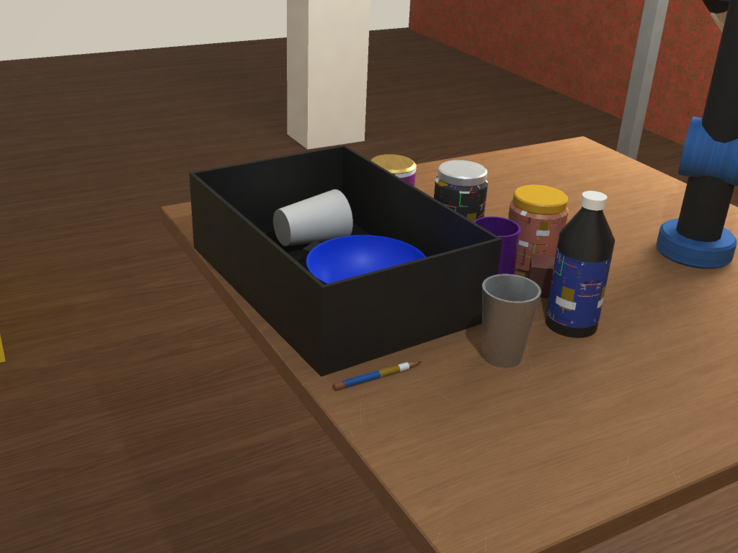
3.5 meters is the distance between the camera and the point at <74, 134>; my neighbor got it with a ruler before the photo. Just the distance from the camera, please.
3.5 meters.
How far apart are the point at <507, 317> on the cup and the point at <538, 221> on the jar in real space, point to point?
Roughly 0.231 meters.
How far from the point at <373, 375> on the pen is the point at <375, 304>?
Roughly 0.074 meters.
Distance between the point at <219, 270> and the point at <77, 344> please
Roughly 1.228 meters.
